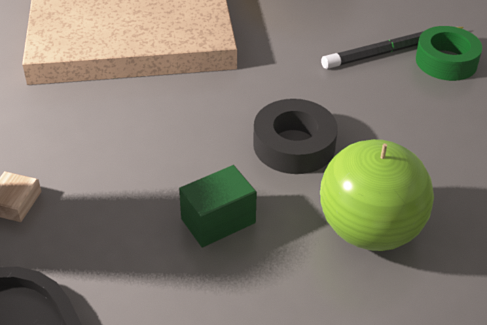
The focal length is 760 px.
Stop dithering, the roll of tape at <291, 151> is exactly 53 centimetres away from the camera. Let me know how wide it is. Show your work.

Distance from the camera = 53.0 cm (your figure)
Endpoints: (253, 136), (336, 136)
Size in the image = 336 − 253 = 83 px
Actual size = distance from the camera × size in the image ÷ focal length = 53.0 × 83 ÷ 760 = 5.8 cm
